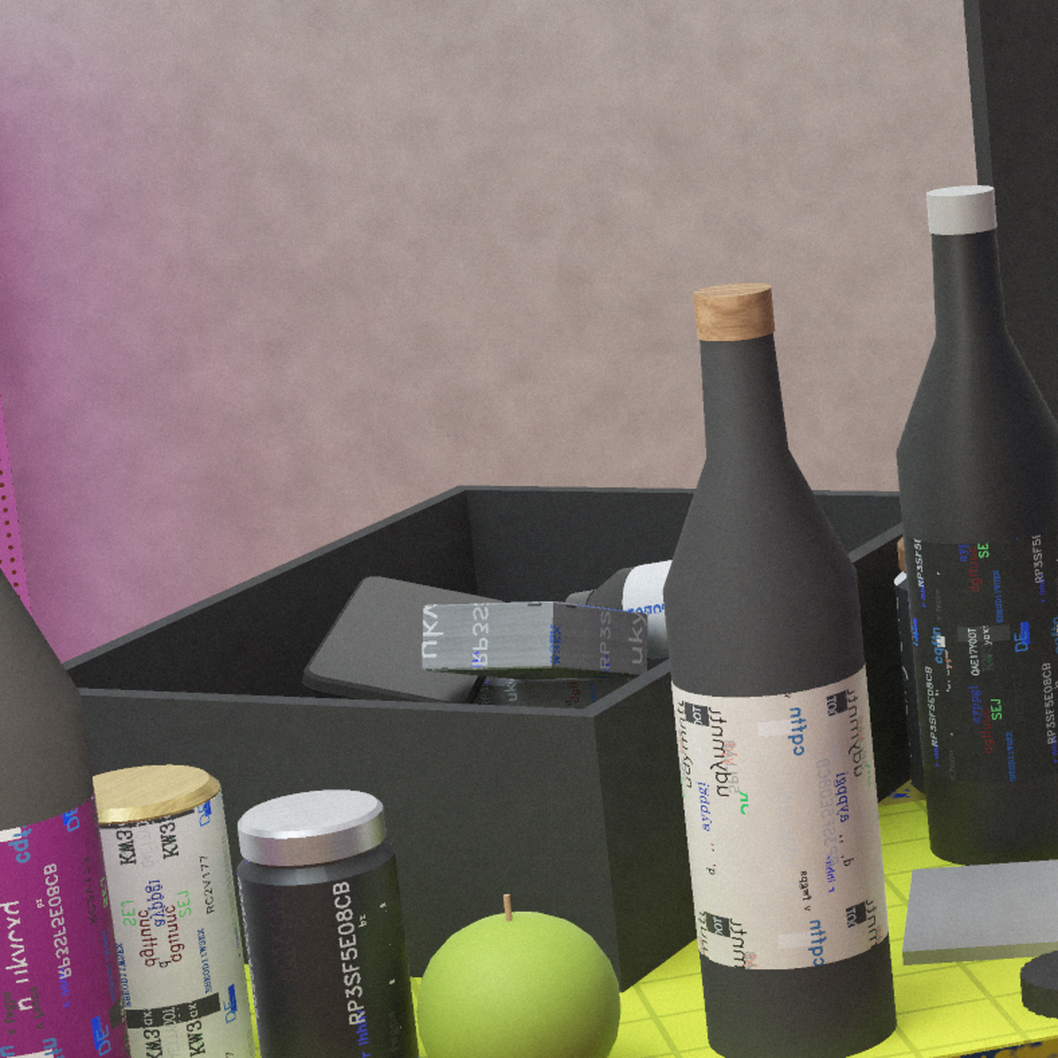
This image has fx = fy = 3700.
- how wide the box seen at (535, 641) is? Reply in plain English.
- In reality, the box seen at (535, 641) is 0.03 meters wide.
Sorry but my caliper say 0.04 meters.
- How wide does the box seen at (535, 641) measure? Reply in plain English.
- Edge to edge, the box seen at (535, 641) spans 0.04 meters.
